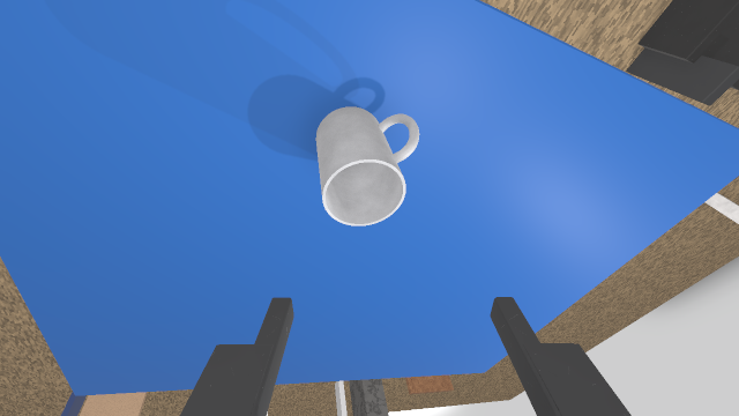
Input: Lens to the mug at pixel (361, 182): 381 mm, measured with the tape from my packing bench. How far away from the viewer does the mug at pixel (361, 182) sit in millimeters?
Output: 381 mm
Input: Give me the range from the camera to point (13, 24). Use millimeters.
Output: About 258 mm
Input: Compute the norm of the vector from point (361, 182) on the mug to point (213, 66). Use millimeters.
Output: About 198 mm
